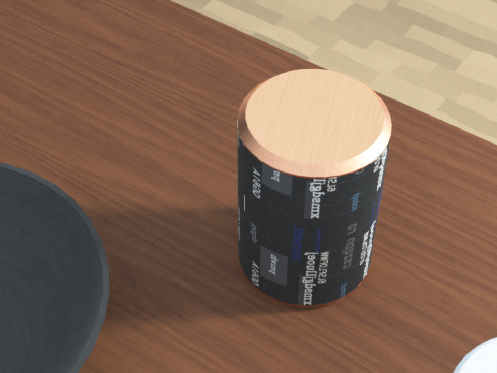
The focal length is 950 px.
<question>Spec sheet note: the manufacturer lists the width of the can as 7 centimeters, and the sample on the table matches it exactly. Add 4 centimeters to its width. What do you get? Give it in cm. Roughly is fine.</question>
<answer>Going by the figure you gave, it's 11 centimeters.</answer>
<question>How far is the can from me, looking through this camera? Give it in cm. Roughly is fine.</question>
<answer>The depth is 43 centimeters.</answer>
